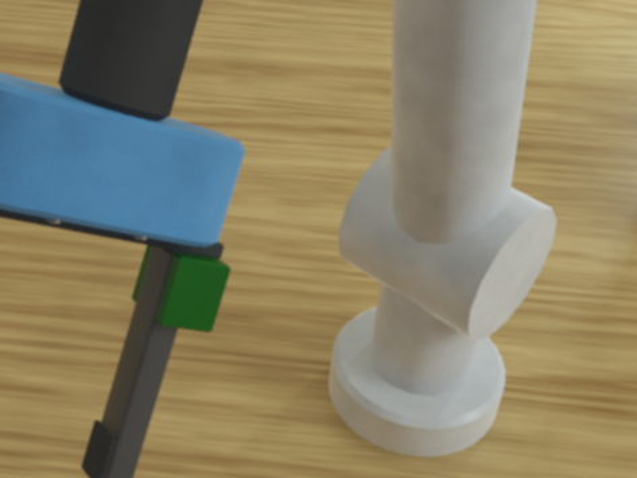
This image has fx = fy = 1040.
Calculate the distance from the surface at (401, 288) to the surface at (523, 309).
From the surface at (401, 288) to the surface at (523, 309) it is 208 mm.
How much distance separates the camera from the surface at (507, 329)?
Seen from the camera, the surface at (507, 329) lies at a depth of 768 mm.
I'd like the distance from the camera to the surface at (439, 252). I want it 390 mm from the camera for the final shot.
Relative to the camera, the surface at (439, 252) sits at a depth of 578 mm.
